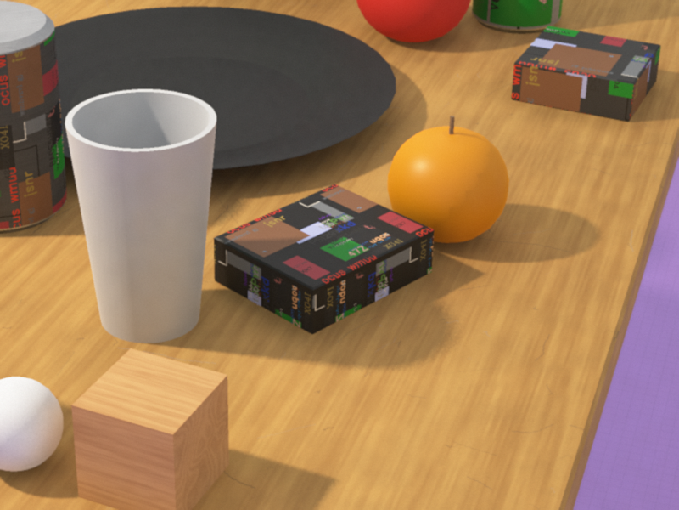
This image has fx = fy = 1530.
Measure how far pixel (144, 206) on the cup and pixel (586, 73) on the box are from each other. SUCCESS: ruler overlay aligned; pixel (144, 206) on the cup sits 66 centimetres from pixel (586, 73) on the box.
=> 66 centimetres
